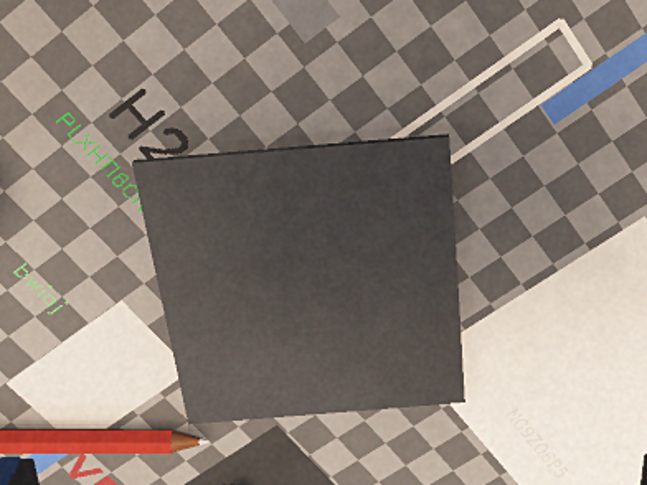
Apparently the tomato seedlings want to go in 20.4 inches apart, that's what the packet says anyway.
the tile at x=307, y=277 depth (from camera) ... 11 inches.
